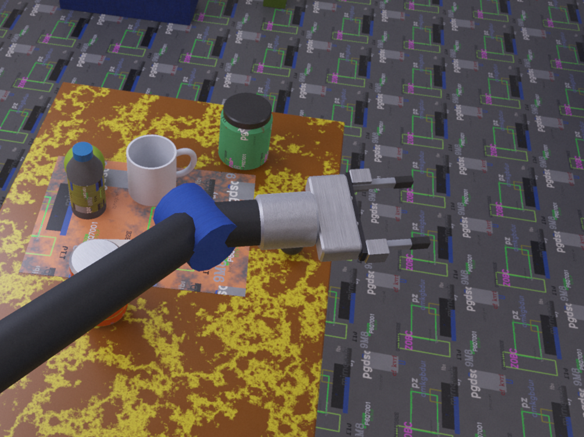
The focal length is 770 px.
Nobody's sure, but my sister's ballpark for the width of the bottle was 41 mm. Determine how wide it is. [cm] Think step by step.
Depth ≈ 116.4 cm
Opposite edges: (68, 182), (103, 178)
Span in the image = √((103 − 68)² + (182 − 178)²) = 35 px
Actual span = depth × span in the image ÷ focal length = 116.4 × 35 ÷ 770 = 5.3 cm
